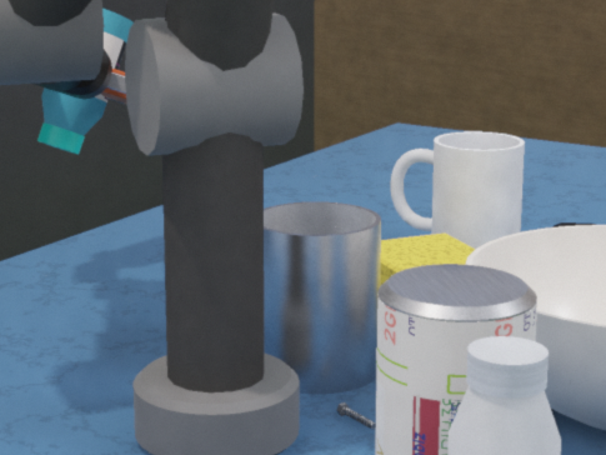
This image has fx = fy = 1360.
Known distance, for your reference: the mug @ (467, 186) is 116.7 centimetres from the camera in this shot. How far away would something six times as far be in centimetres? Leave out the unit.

700.2

